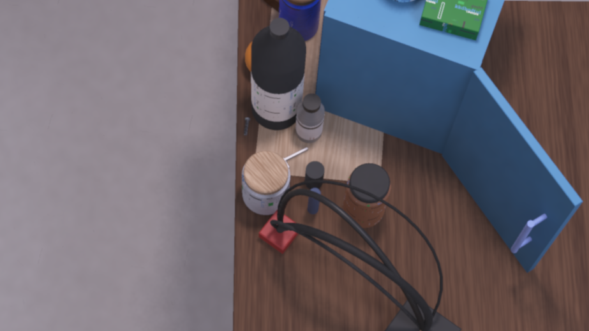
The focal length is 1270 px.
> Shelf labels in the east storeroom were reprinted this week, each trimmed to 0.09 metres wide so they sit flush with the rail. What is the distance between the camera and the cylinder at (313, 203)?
2.1 metres.
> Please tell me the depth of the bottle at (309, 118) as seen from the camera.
2.11 metres.
